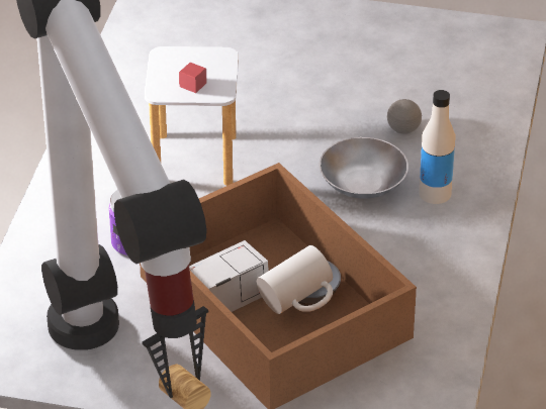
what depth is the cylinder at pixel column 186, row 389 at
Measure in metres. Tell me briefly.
Roughly 3.04m from the viewpoint.
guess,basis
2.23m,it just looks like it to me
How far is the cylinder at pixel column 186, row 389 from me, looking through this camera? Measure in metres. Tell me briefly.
It's 3.04m away.
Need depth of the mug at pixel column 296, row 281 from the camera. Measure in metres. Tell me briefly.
It's roughly 3.48m from the lens.
